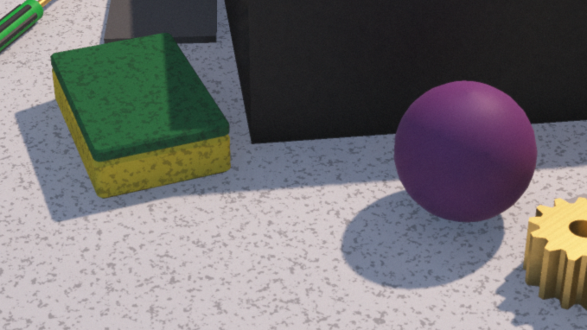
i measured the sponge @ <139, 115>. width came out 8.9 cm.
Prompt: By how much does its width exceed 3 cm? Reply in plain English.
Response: That comes to 5.9 cm.

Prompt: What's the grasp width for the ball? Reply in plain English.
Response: 7.4 cm

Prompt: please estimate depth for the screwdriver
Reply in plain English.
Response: That's 84.1 cm.

